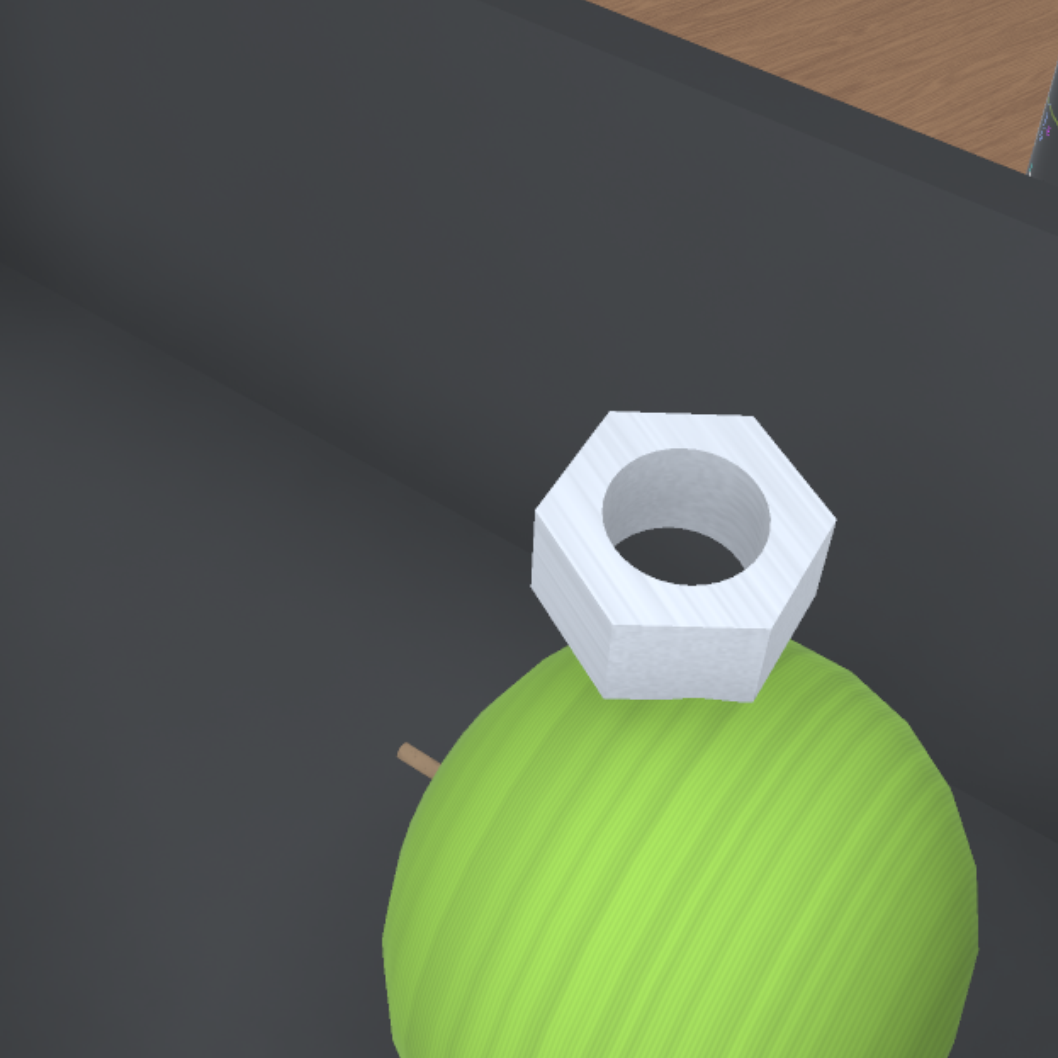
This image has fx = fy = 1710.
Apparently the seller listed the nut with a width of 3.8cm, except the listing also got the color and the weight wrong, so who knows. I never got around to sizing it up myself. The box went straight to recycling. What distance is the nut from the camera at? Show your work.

Actual span ≈ 3.6 cm
Edges: (534, 552), (824, 562)
Span in the image = √((824 - 534)² + (562 - 552)²) = 290 px
Depth = focal length × actual span / span in the image = 1710 × 3.6 / 290 = 21.2 cm
